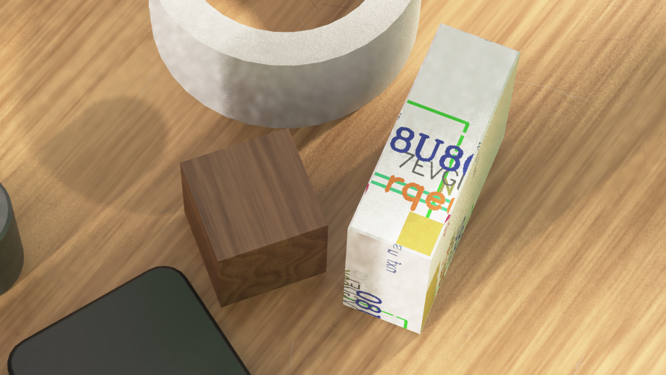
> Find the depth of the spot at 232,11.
Approx. 84 centimetres
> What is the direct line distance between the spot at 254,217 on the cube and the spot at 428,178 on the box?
Approx. 6 centimetres
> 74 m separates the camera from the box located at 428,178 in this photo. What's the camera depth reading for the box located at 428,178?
Roughly 74 centimetres. The 74 m figure must have the wrong number or unit.
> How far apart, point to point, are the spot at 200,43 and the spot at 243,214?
Approx. 7 centimetres
